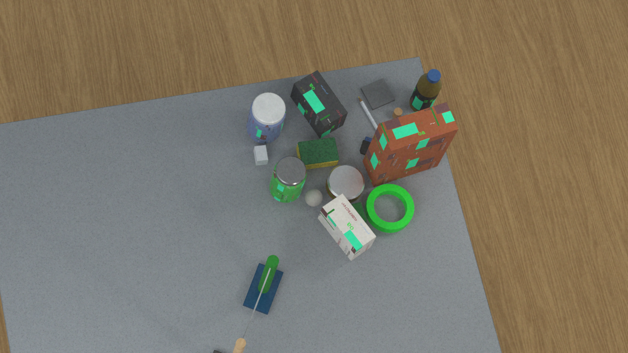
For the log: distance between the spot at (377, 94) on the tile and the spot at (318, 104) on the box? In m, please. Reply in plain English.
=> They're about 0.17 metres apart.
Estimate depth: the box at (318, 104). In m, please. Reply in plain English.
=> Somewhere near 3.44 metres.
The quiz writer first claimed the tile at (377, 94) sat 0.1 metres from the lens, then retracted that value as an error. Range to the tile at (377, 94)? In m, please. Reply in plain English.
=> The depth is 3.54 metres.
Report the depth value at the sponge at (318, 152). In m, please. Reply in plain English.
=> It's 3.43 metres away.
